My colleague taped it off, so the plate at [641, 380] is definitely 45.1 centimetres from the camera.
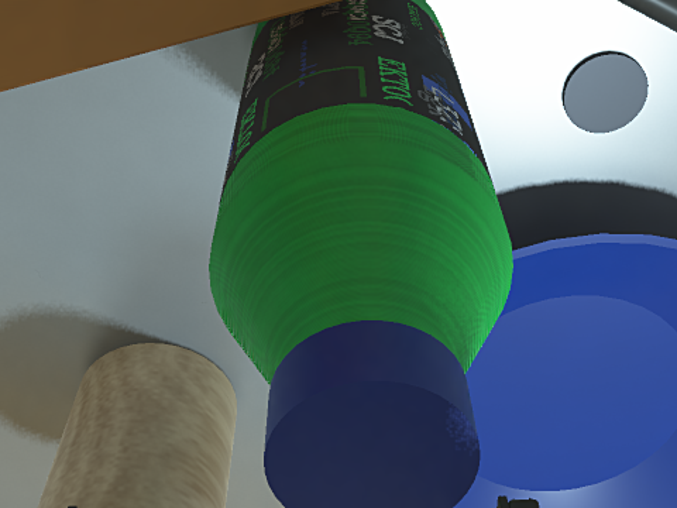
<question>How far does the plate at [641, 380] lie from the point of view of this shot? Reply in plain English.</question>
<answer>You said it's 45.1 centimetres.</answer>
